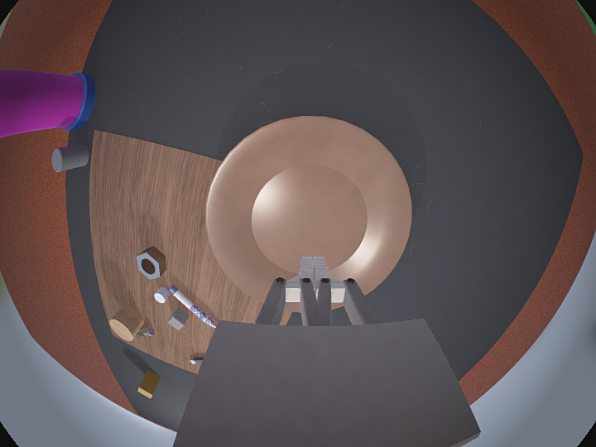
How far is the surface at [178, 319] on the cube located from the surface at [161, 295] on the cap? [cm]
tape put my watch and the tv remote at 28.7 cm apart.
About 4.6 cm.

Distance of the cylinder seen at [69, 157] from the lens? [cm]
About 17.6 cm.

